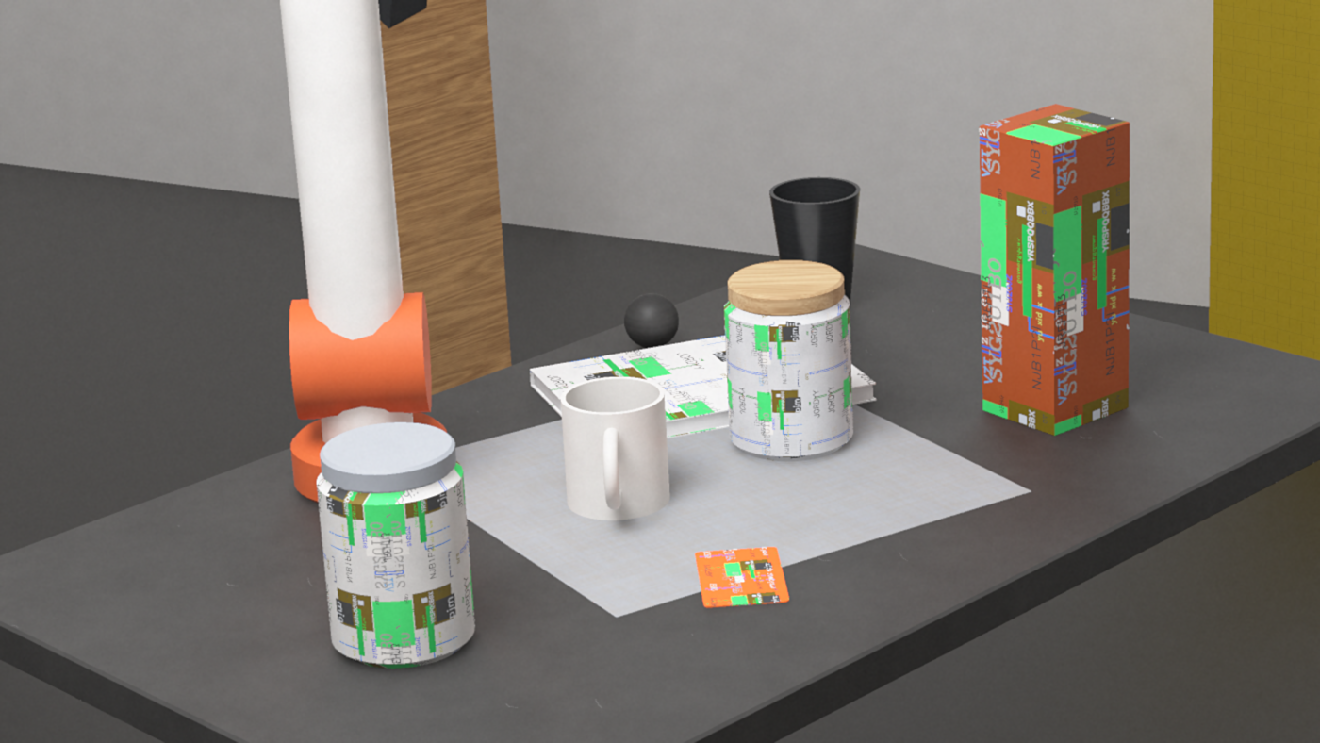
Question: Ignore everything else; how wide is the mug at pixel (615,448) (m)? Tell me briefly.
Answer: 0.07m

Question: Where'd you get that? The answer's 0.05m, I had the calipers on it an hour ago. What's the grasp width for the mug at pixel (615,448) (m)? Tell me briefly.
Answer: 0.05m wide.

